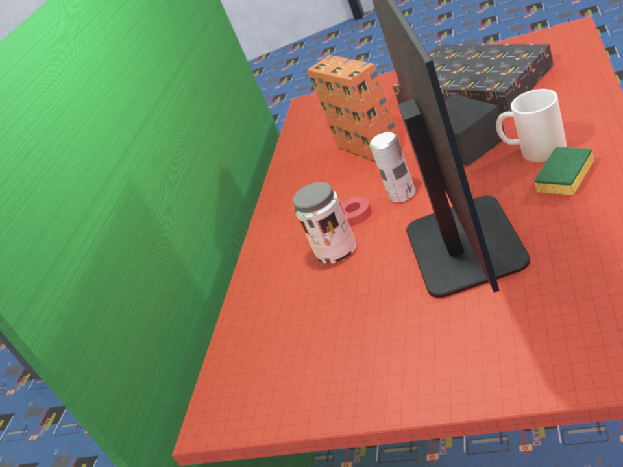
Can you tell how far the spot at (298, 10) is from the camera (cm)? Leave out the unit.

416.2

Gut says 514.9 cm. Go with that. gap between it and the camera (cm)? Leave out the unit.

416.2

